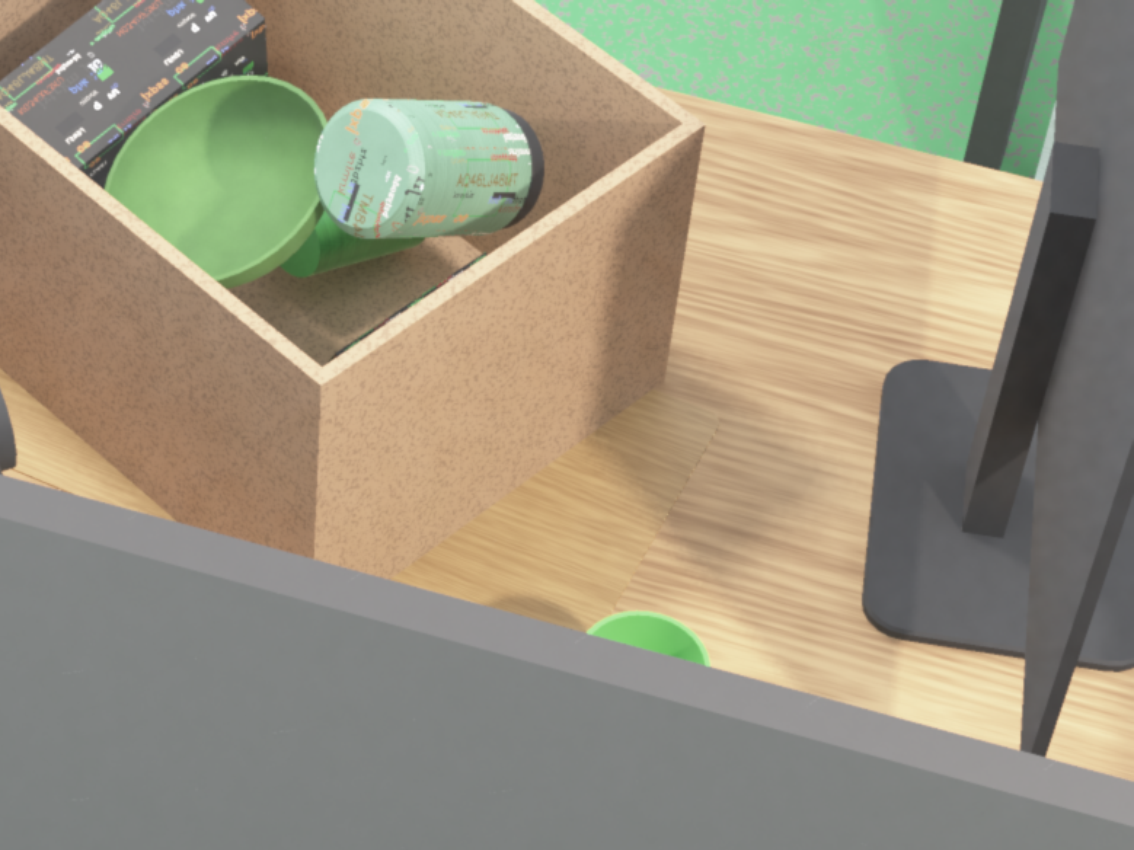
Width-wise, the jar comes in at 0.07 m.
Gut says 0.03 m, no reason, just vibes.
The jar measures 0.07 m across.
